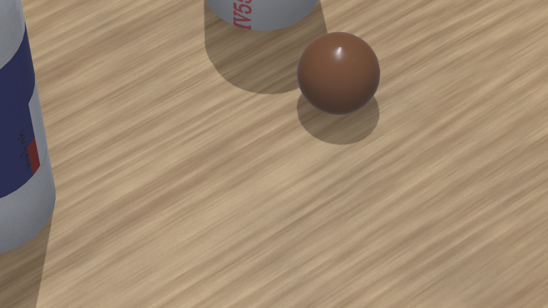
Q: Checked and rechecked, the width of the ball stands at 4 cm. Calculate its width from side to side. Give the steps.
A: Real size = 4.0 cm (from the question)
Answer: 4.0 cm
